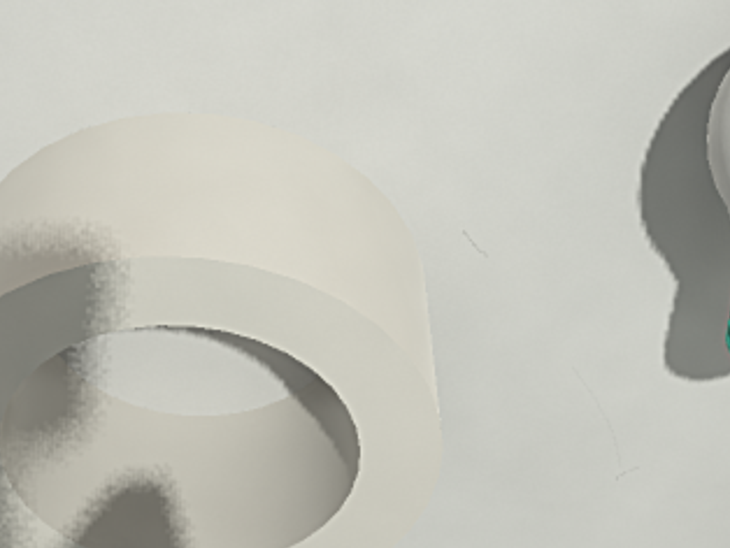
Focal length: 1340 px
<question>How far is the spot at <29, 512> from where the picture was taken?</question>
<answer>29.2 cm</answer>
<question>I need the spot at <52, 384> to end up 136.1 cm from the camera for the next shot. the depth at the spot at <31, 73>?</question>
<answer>27.5 cm</answer>
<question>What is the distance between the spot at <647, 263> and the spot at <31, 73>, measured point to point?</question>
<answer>14.7 cm</answer>
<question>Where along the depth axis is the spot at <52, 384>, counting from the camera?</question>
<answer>31.9 cm</answer>
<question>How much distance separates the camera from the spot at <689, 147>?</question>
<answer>29.4 cm</answer>
